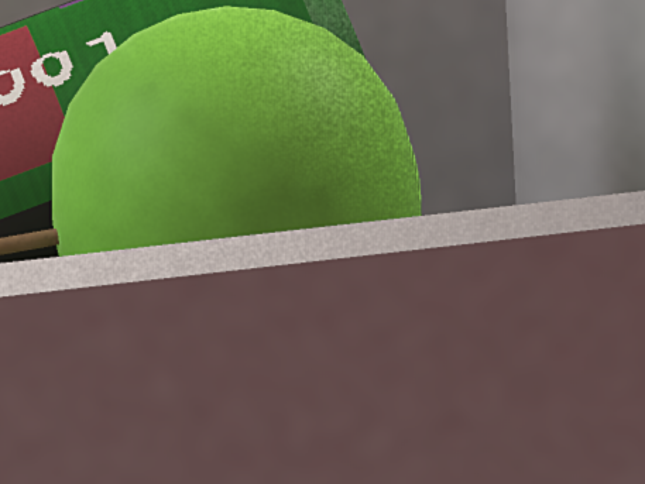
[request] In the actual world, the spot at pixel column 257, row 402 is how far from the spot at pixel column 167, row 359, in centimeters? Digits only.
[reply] 1.4
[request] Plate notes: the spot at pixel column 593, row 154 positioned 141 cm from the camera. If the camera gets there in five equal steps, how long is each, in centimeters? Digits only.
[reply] 28.2
